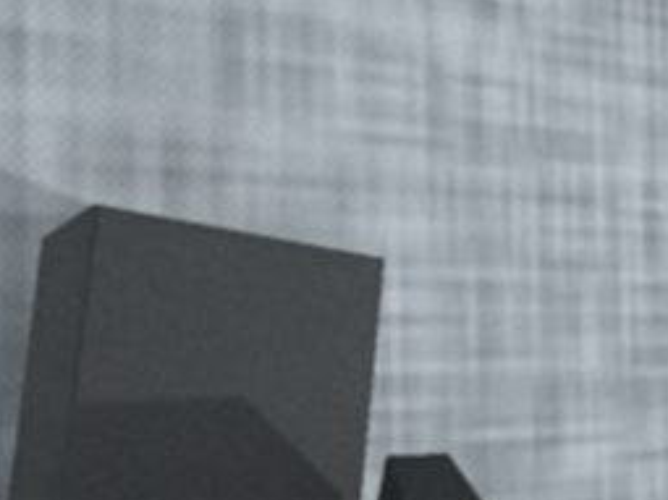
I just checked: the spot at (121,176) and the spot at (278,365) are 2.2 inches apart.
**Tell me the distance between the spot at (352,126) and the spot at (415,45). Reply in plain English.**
Straight line: 1 inch.

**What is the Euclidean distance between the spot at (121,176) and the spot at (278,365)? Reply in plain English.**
The answer is 2.2 inches.

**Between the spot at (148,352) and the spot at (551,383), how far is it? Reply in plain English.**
Straight line: 4.9 inches.

